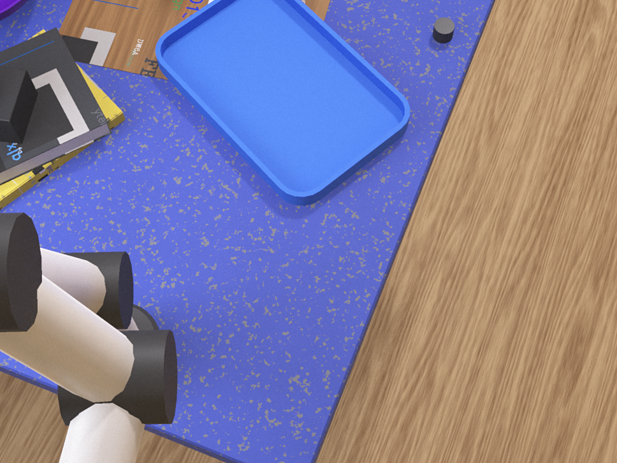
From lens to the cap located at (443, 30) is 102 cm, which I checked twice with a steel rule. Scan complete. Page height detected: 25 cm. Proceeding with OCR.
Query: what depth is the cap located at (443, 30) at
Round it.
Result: 102 cm
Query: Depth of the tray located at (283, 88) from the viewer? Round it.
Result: 101 cm
